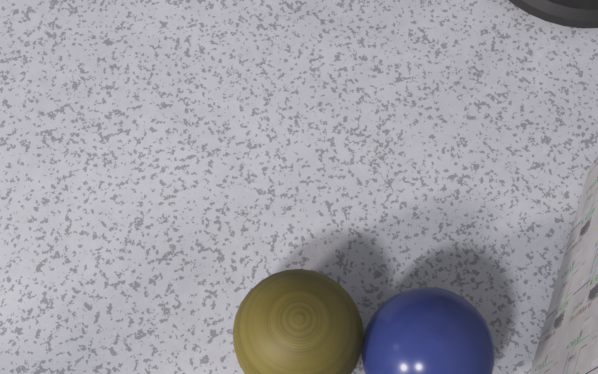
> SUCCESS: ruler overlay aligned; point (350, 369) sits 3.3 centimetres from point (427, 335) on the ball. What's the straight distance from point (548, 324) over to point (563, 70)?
12.5 centimetres
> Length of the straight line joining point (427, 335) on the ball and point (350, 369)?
3.3 centimetres
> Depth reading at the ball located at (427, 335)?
30 centimetres
